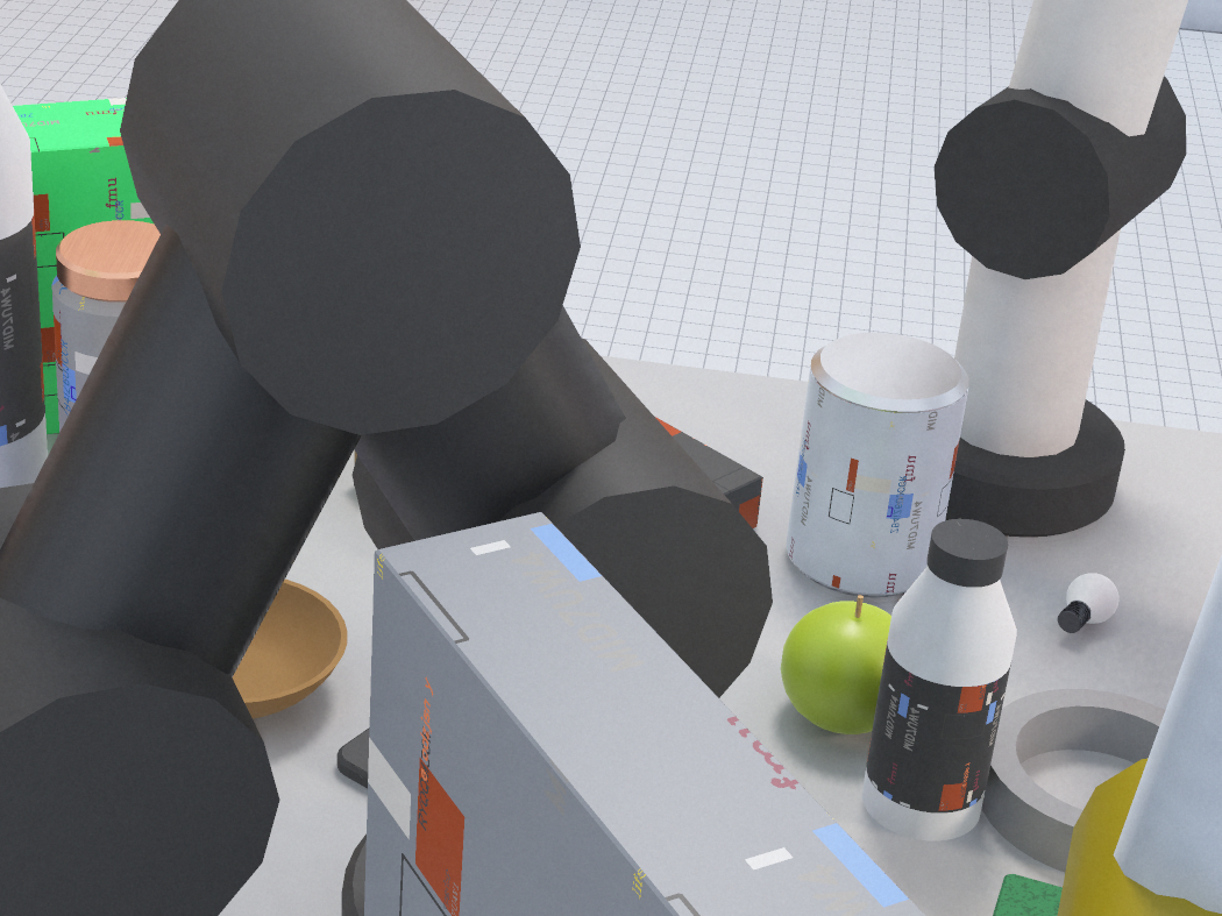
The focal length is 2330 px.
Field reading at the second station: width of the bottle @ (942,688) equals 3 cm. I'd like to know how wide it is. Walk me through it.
True span = 3.0 cm (your figure)
There's nothing to calculate: the width is 3.0 cm.
